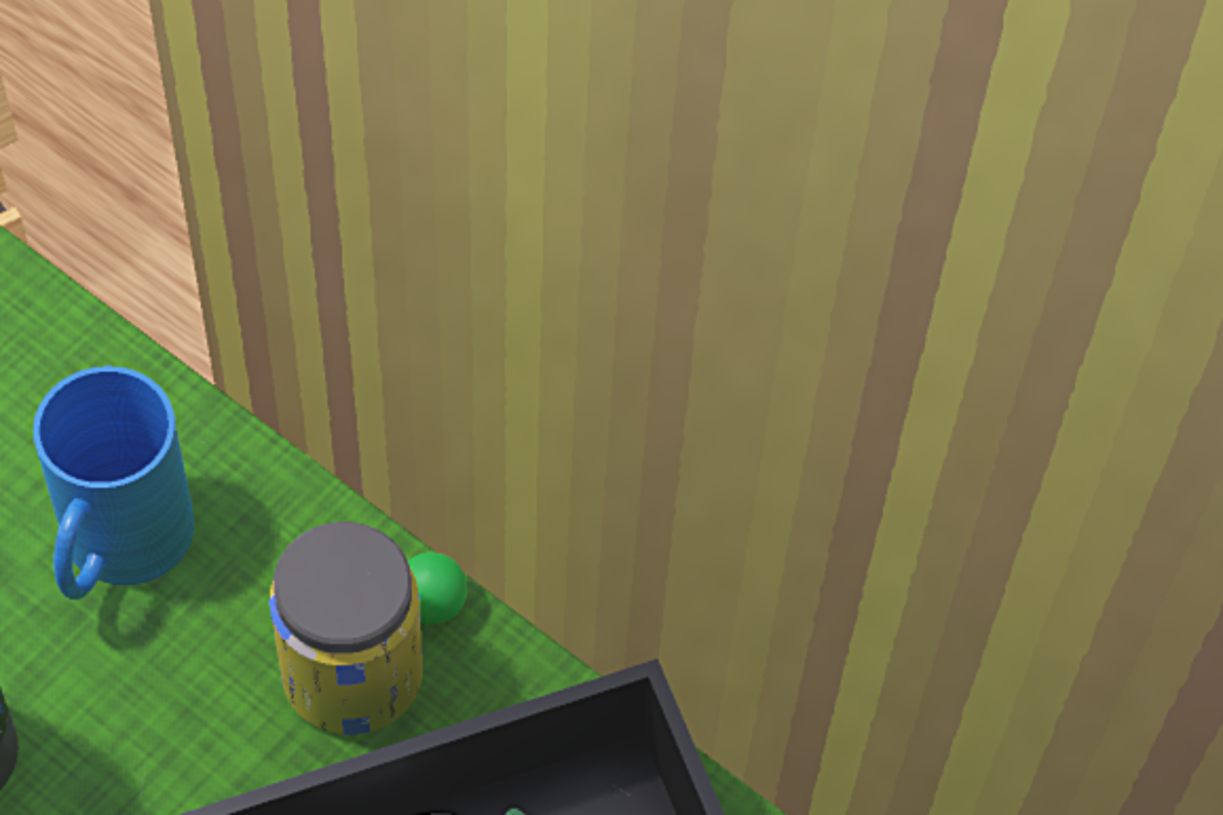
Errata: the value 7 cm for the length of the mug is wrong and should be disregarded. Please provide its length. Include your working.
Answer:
Depth ≈ 156.8 cm
Opposite edges: (97, 367), (130, 584)
Apparent size = sqrt((130 - 97)^2 + (584 - 367)^2) = 219 px
Focal length ≈ 2880 px
Real size = depth * apparent size / focal length = 156.8 * 219 / 2880 = 11.9 cm
